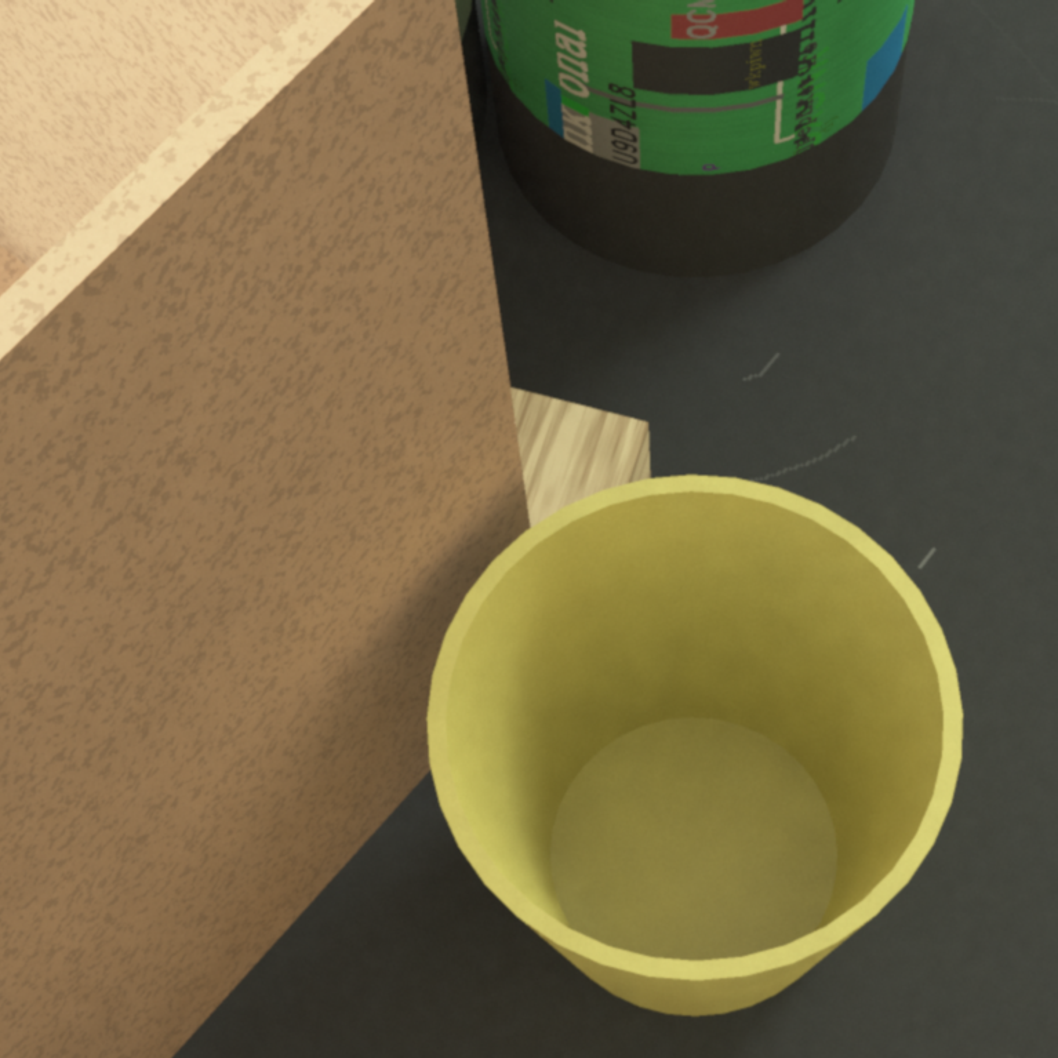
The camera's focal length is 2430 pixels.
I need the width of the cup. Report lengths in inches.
3.4 in

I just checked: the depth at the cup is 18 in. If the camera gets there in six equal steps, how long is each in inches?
3 in

